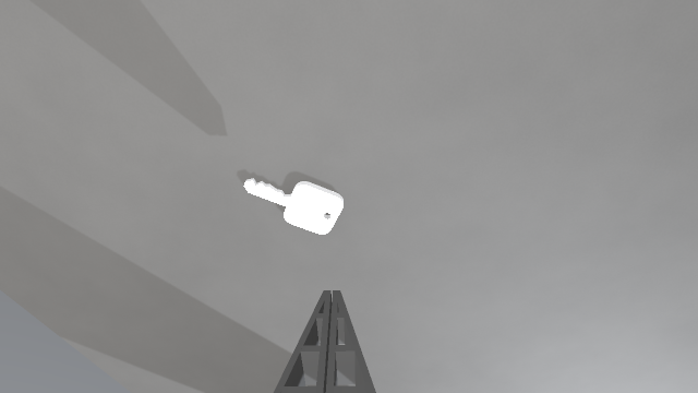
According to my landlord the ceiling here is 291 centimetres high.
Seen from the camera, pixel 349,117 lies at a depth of 15 centimetres.
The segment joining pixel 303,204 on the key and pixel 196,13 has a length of 9 centimetres.
